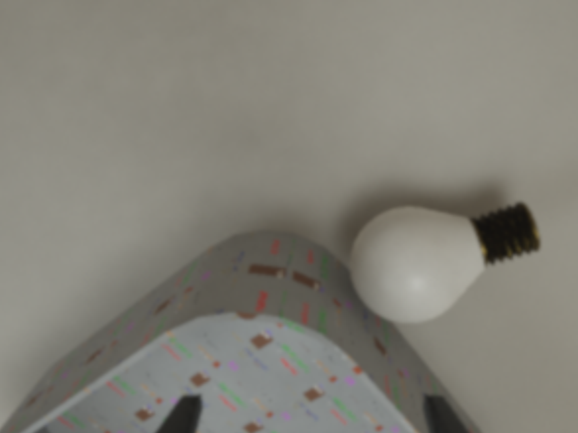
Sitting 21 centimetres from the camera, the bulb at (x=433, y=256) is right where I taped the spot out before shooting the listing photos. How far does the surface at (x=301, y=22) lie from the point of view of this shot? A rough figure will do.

The depth is 23 centimetres.

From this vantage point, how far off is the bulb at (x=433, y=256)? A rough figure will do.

From what you told me, 21 centimetres.

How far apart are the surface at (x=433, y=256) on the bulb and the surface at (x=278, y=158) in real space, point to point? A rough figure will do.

I get 9 centimetres.

